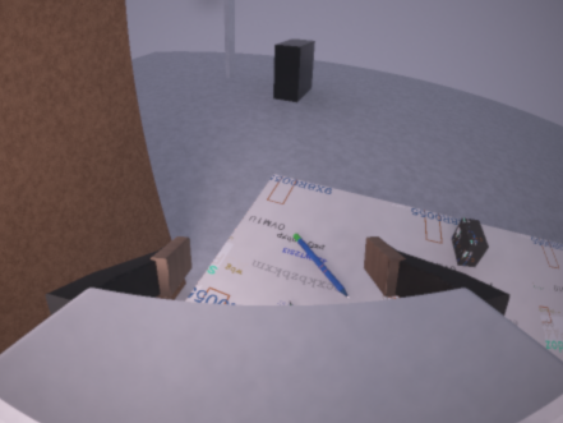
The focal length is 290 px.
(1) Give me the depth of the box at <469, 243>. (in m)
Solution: Approximately 0.358 metres.
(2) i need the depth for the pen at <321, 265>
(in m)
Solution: Approximately 0.379 metres.
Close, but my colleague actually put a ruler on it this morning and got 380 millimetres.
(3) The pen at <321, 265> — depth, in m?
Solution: 0.38 metres.
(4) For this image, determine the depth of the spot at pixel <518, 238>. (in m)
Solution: Approximately 0.422 metres.
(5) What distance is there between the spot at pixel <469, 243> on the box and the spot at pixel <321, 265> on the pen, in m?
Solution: Approximately 0.224 metres.
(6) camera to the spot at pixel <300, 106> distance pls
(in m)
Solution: Approximately 2.458 metres.
